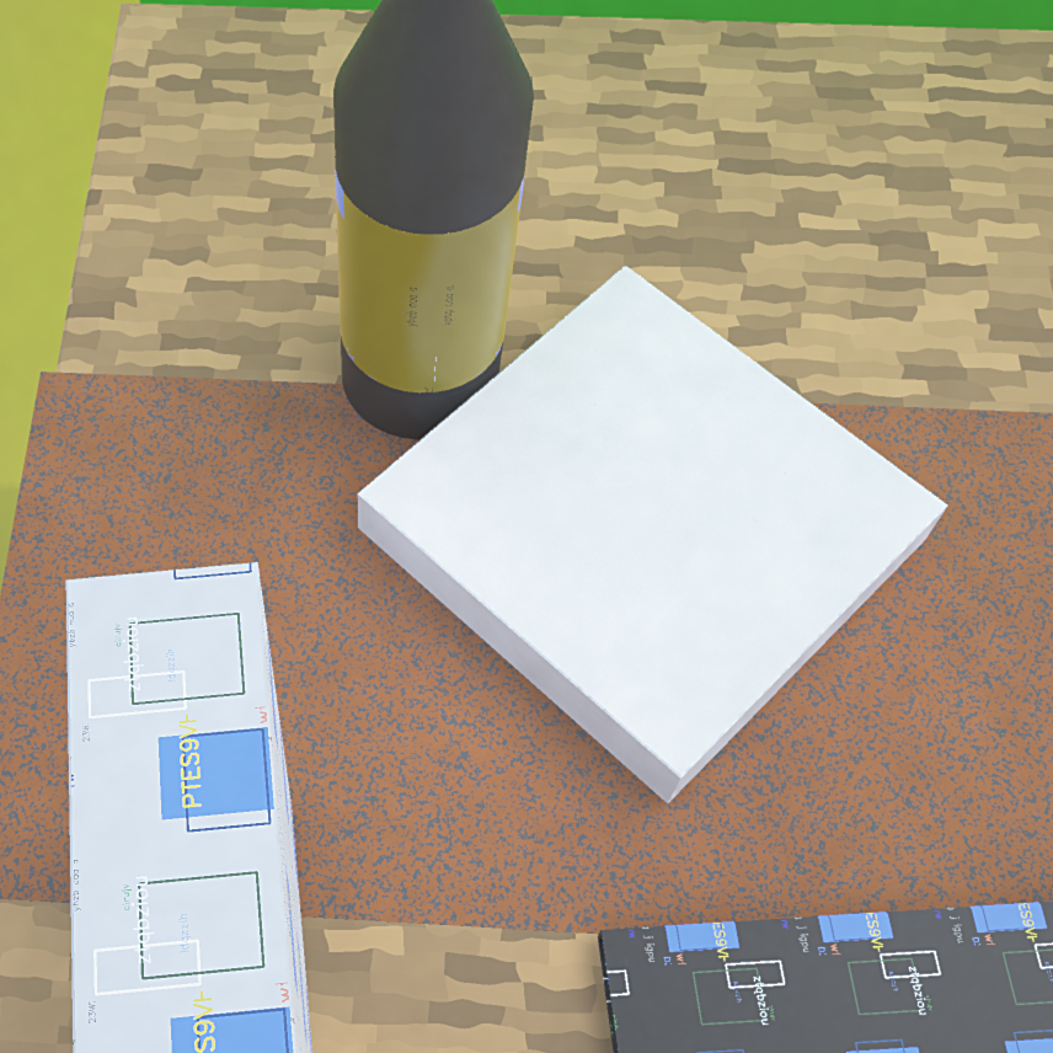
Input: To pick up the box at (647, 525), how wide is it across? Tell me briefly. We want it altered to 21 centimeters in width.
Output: About 18.6 centimeters.
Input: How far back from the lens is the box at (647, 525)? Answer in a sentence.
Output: The depth is 68.2 centimeters.
